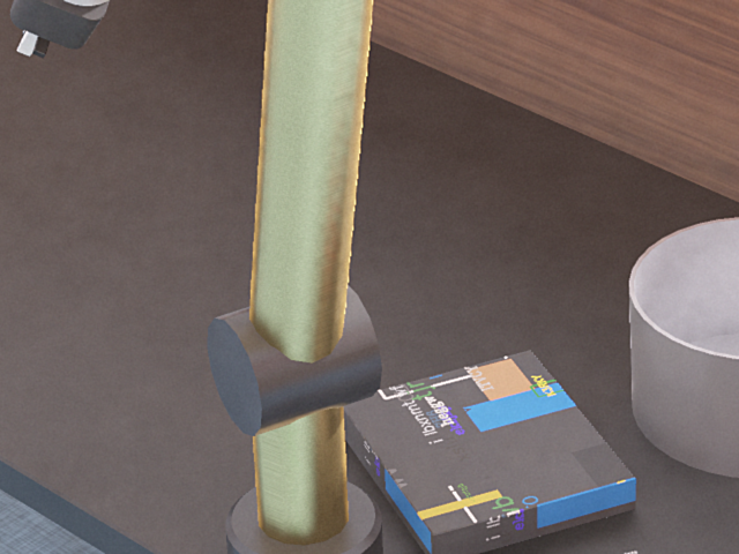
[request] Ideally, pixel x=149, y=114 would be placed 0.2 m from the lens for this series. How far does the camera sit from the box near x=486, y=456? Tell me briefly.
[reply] Roughly 2.1 m from the viewpoint.
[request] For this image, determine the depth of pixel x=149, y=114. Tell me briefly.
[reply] Its depth is about 2.53 m.
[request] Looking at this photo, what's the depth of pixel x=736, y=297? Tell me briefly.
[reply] Pixel x=736, y=297 sits about 2.23 m away.
